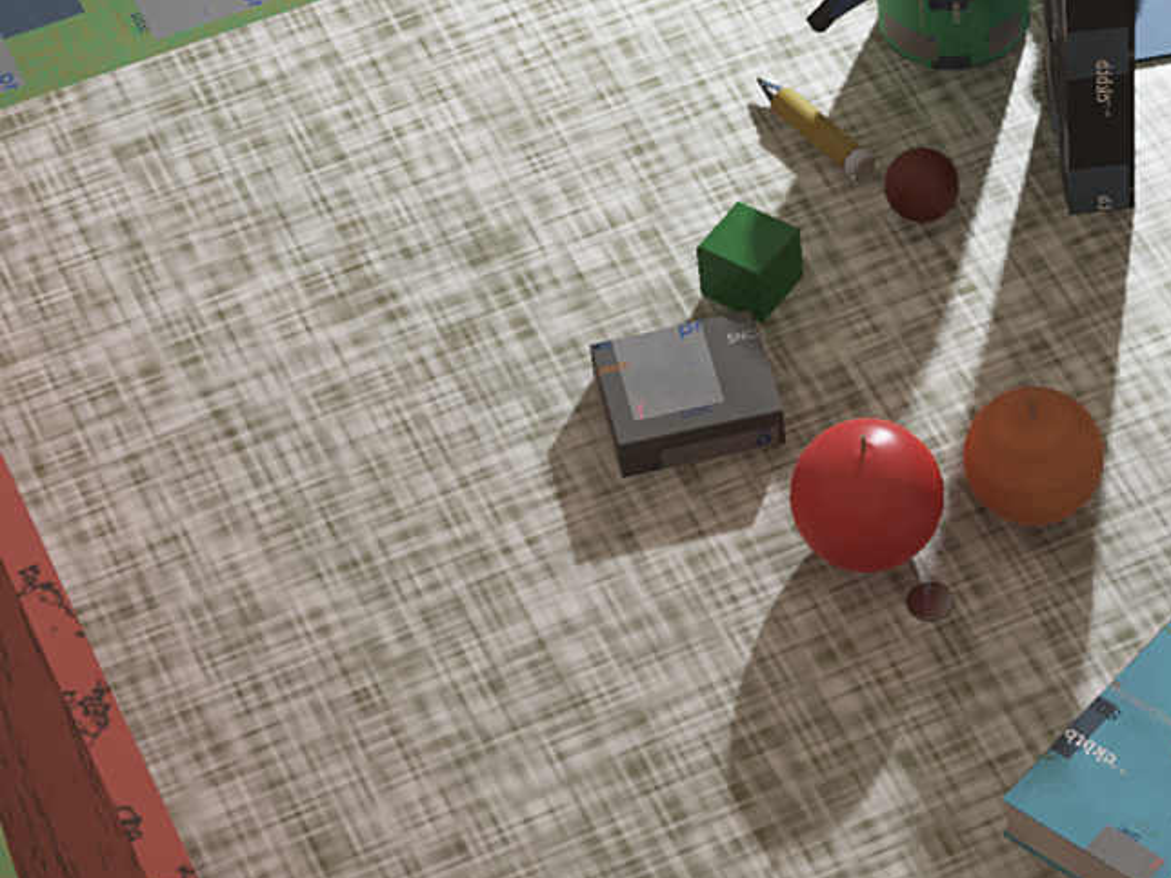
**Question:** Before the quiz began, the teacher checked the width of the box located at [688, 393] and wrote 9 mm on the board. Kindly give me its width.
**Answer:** About 9 cm, going by the photo. Is 9 mm a typo?

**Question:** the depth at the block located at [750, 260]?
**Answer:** Somewhere near 246 cm.

